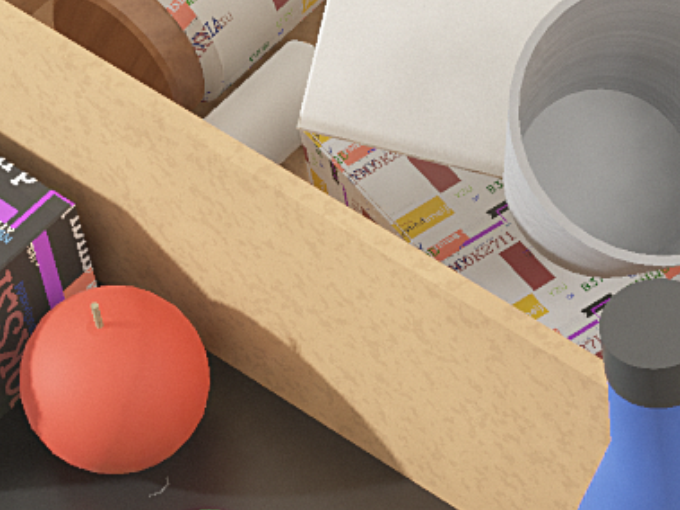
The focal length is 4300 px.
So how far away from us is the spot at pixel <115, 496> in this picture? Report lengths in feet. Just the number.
4.6
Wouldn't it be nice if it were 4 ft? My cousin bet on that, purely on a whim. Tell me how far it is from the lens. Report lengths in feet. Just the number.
4.6
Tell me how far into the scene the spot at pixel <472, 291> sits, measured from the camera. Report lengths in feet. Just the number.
4.2
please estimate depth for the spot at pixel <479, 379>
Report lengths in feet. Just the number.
4.3
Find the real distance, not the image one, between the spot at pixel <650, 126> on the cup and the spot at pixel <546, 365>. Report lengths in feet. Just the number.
0.4
